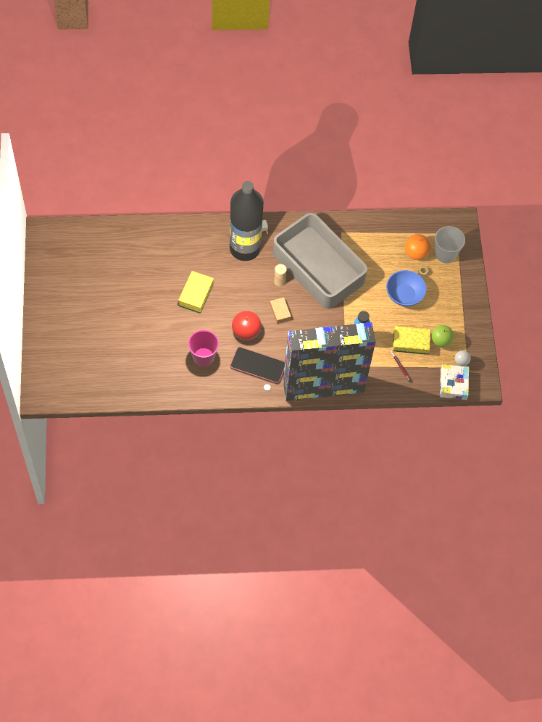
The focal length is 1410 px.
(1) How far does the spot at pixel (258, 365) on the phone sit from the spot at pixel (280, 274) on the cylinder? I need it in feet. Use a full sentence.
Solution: In the real scene, the spot at pixel (280, 274) on the cylinder and the spot at pixel (258, 365) on the phone are separated by 0.9ft, point to point.
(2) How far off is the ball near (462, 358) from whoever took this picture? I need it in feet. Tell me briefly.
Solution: The scene depth at the ball near (462, 358) is 12.4ft.
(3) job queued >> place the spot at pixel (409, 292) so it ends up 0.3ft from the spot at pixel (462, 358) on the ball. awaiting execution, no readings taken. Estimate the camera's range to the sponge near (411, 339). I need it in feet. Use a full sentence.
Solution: Seen from the camera, the sponge near (411, 339) lies at a depth of 12.5ft.
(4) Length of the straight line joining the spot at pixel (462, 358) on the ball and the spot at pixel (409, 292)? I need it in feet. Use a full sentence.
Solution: The Euclidean distance from the spot at pixel (462, 358) on the ball to the spot at pixel (409, 292) measures 0.8ft.
